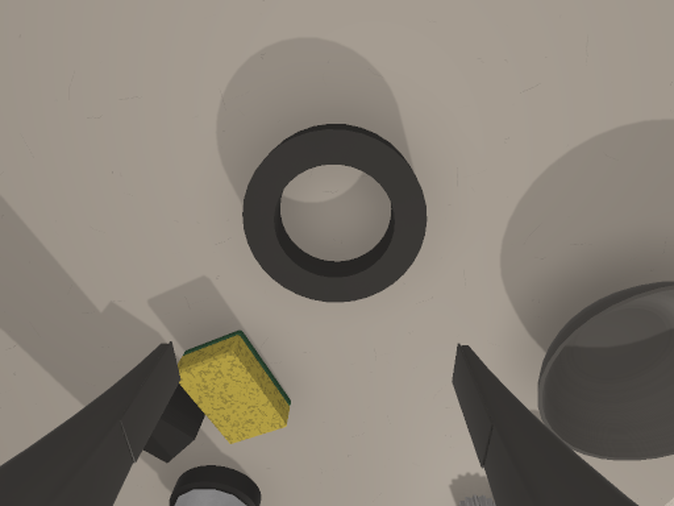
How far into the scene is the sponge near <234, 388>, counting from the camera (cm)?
29.9cm

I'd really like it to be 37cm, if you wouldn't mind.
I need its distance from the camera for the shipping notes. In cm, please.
29.9cm

